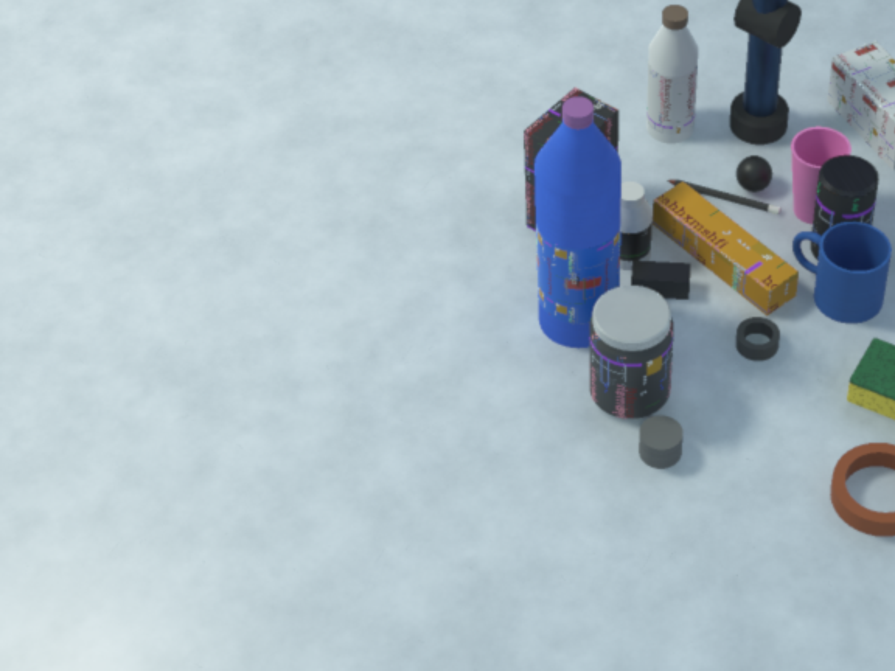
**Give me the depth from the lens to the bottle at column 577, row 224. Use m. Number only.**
2.04

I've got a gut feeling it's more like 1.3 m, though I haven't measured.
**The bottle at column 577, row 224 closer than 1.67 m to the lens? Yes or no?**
No

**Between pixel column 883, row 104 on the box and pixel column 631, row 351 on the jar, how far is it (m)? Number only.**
0.51

